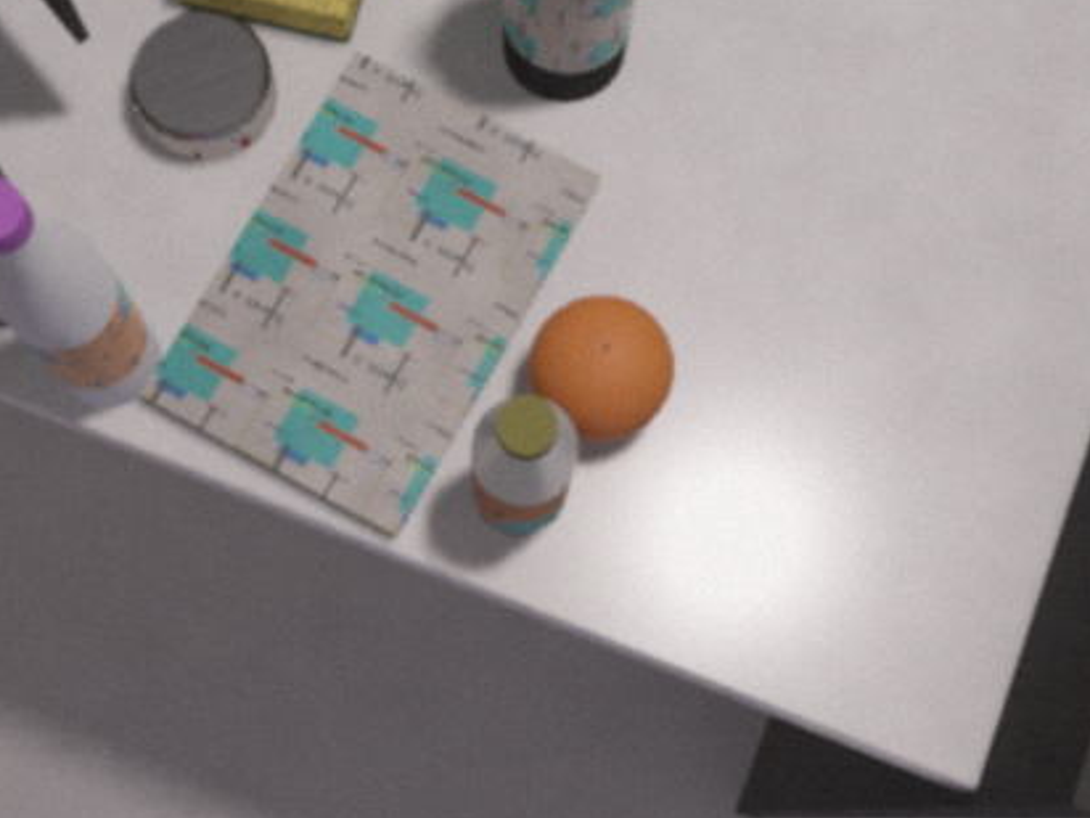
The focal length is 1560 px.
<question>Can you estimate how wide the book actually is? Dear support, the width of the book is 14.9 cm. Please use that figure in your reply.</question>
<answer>14.9 cm</answer>
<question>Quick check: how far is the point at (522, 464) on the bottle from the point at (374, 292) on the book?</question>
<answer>about 17.2 cm</answer>
